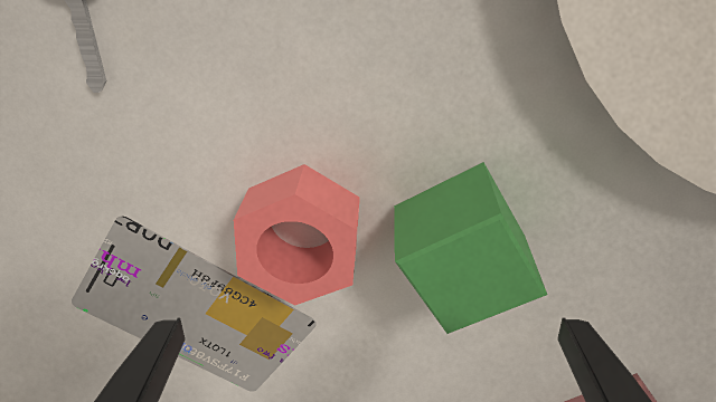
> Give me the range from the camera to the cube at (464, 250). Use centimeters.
About 14.8 cm
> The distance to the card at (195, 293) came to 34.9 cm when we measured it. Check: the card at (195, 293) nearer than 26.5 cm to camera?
Nope
